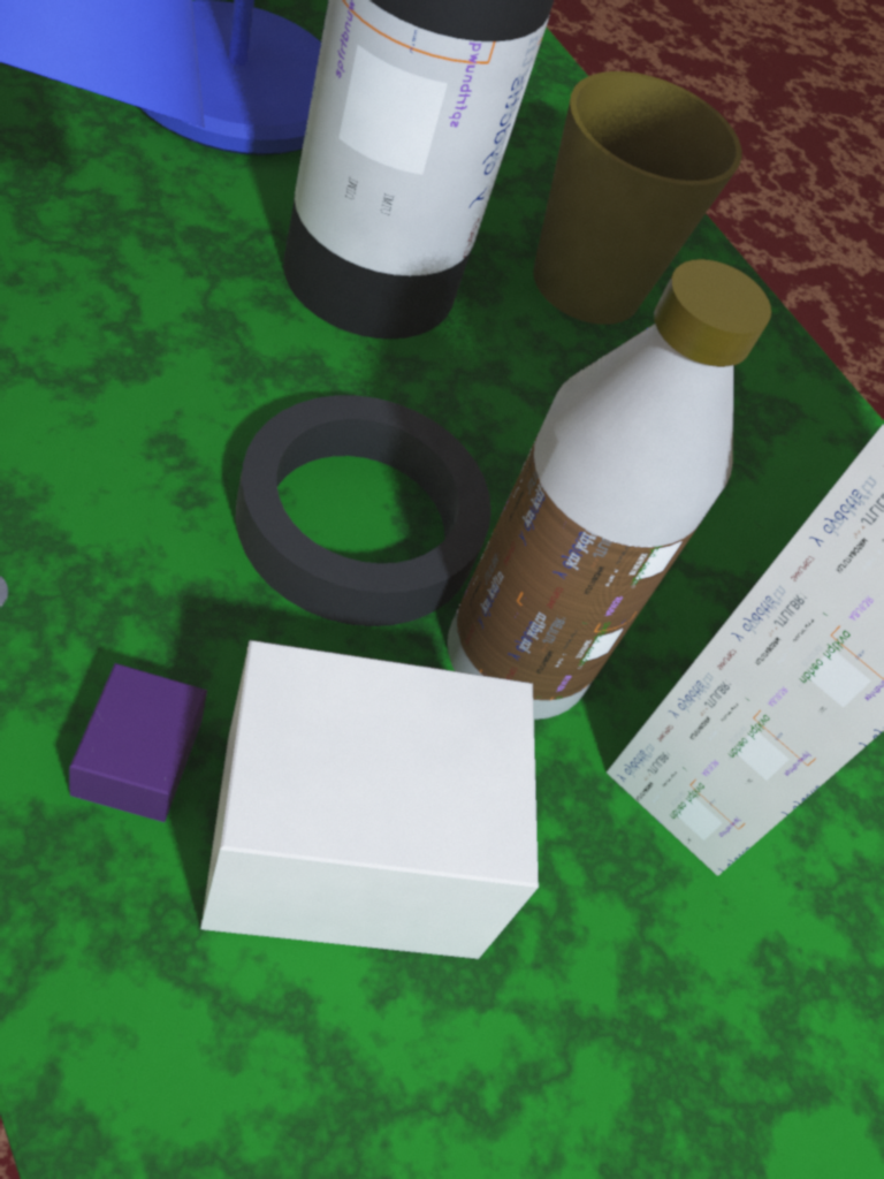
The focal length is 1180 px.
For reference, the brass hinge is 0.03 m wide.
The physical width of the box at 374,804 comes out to 0.1 m.
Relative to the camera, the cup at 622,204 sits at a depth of 0.55 m.
